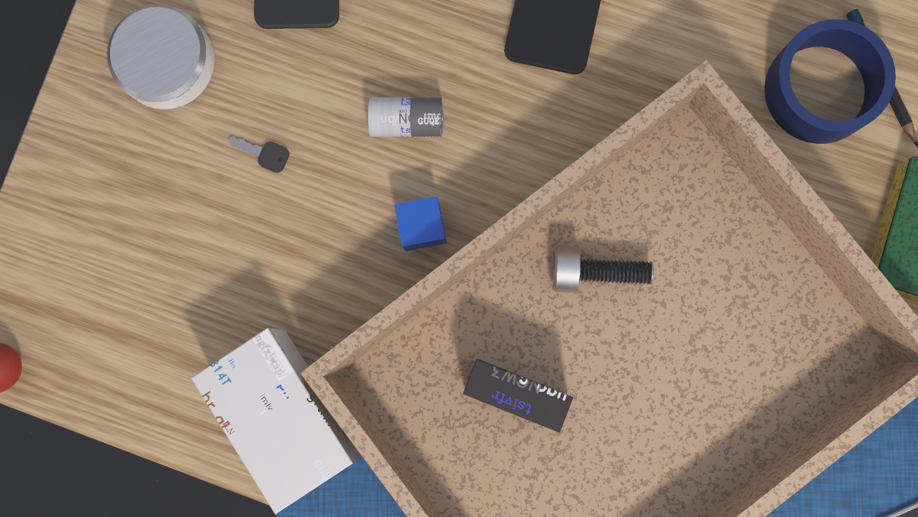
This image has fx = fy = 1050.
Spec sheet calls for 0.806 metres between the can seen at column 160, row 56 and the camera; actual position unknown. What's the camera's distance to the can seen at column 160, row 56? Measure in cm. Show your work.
Actual size ≈ 8.9 cm
Opposite edges: (122, 19), (199, 95)
Size in pixels = √((199 - 122)² + (95 - 19)²) = 108 px
Distance from the camera = focal length × actual size / size in pixels = 1050 × 8.9 / 108 = 86.5 cm
